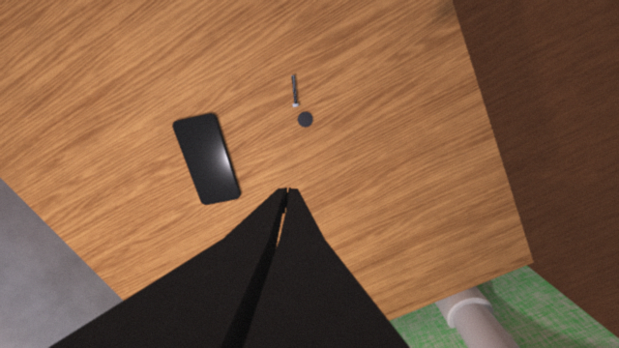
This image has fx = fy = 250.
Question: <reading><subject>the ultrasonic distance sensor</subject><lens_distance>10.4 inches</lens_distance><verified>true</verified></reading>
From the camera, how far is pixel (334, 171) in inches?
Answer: 16.2 inches

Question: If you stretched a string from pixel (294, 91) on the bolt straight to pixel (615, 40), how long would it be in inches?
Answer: 64.4 inches

